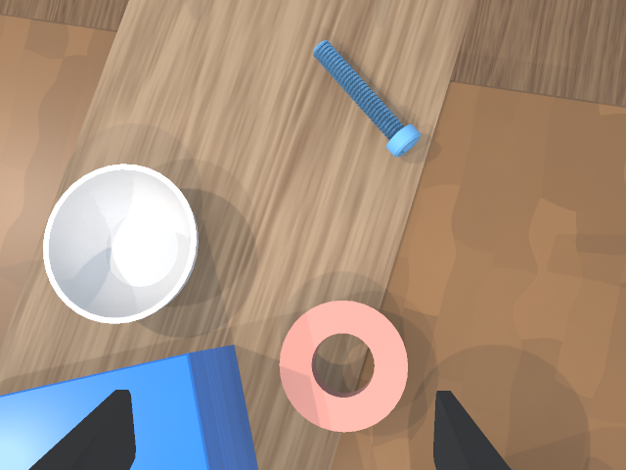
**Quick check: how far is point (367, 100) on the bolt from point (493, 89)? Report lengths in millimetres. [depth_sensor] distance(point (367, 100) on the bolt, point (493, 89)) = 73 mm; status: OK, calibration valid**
73 mm

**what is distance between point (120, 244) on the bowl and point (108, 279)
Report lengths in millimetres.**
about 21 mm

